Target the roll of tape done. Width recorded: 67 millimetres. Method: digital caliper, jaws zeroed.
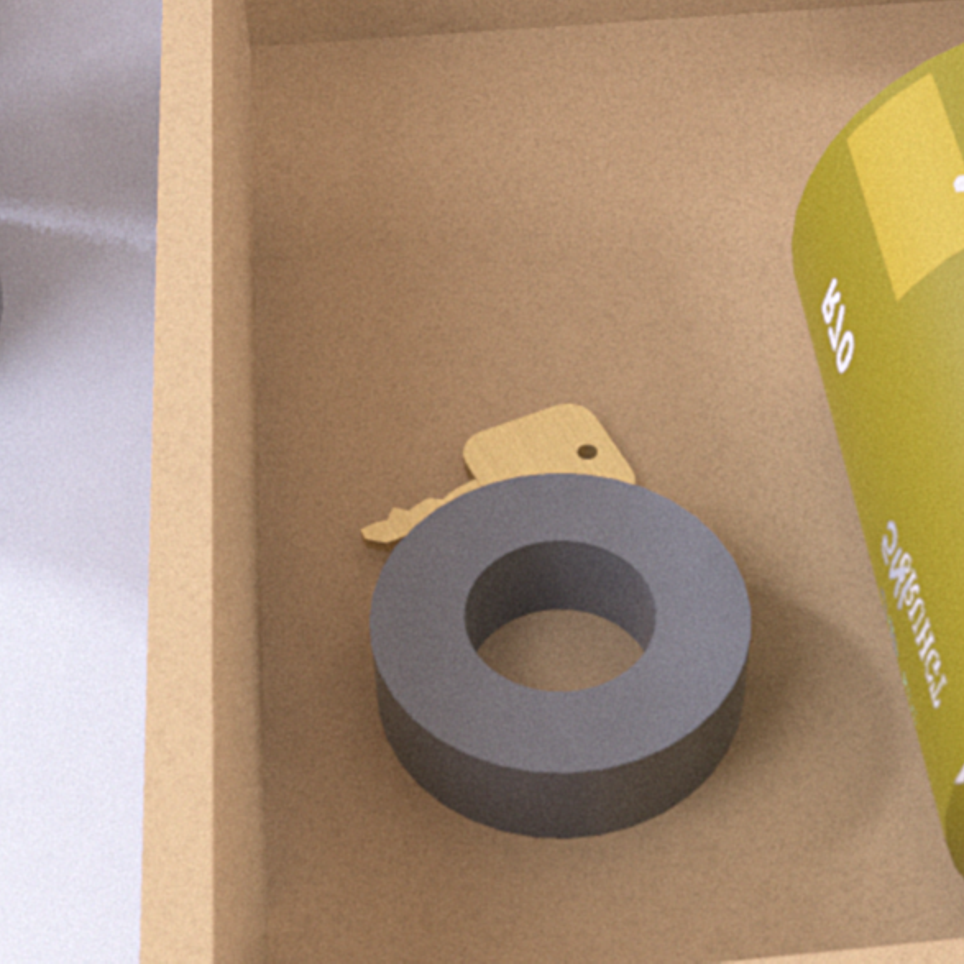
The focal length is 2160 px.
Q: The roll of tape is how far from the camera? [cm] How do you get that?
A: Actual span = 6.7 cm, as given
Edges: (373, 656), (748, 656)
Span in pixels = 748 - 373 = 375 px
Depth = focal length × actual span / span in pixels = 2160 × 6.7 / 375 = 38.6 cm
